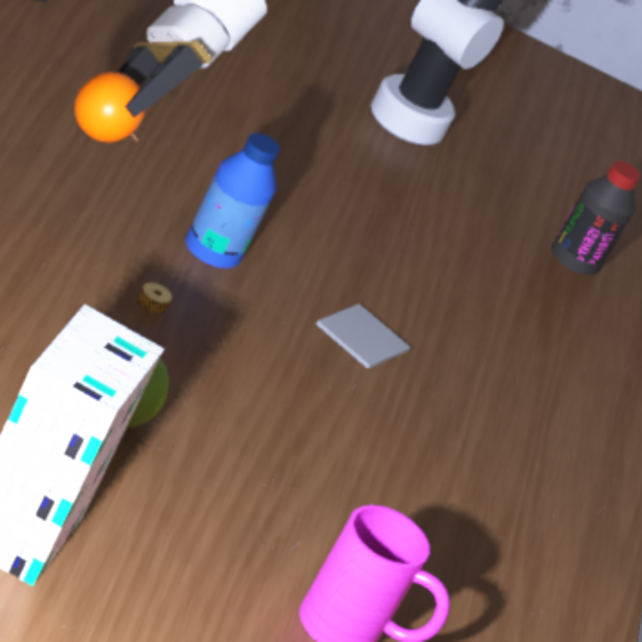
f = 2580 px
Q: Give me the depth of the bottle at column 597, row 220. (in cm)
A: 255 cm
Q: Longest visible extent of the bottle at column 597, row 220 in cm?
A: 12 cm
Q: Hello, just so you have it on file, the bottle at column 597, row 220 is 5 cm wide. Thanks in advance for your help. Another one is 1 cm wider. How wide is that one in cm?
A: 6 cm
